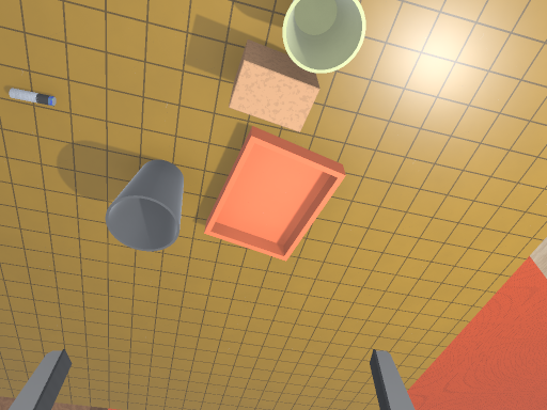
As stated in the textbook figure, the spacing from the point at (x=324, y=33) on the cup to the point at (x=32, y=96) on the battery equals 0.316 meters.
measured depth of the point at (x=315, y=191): 0.503 meters
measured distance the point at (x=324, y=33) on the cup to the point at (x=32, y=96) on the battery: 0.316 meters
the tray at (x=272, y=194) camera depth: 0.506 meters
